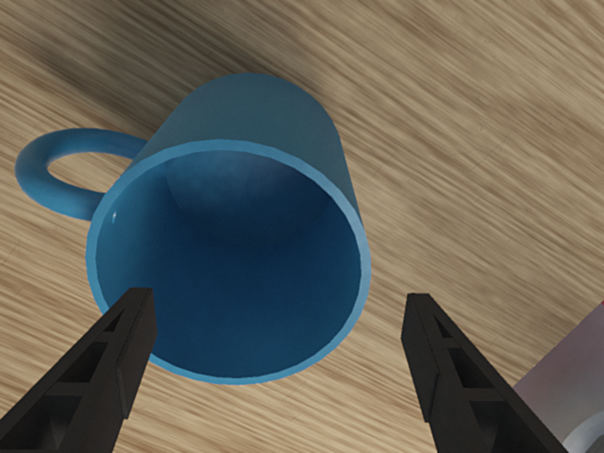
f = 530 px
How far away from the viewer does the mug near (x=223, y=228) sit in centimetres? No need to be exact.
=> I'd estimate 26 centimeters.
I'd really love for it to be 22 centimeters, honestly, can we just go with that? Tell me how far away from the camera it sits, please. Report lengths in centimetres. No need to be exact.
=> About 26 centimeters from the camera.
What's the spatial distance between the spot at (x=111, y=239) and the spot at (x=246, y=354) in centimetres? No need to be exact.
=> Around 6 centimeters.
